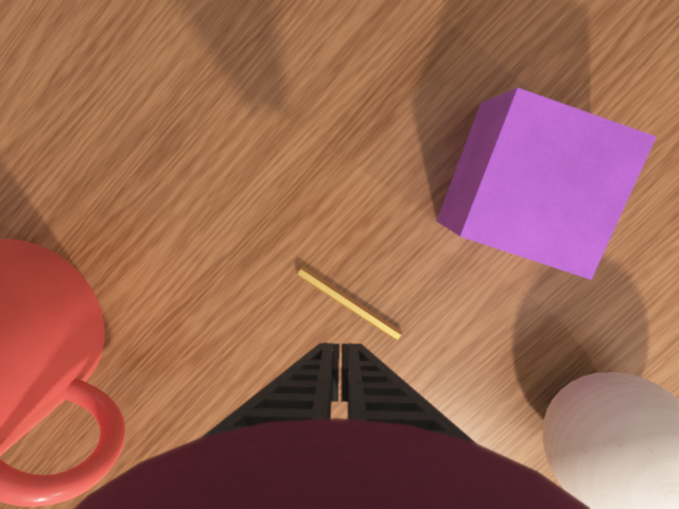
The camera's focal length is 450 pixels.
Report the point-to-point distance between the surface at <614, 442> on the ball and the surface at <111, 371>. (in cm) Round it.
Estimated: 23 cm.
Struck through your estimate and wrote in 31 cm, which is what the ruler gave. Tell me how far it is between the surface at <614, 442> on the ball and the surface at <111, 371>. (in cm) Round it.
No need to estimate: it's 31 cm.
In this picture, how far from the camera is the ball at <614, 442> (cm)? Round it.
24 cm.
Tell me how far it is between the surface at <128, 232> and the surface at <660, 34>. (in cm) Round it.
I get 34 cm.
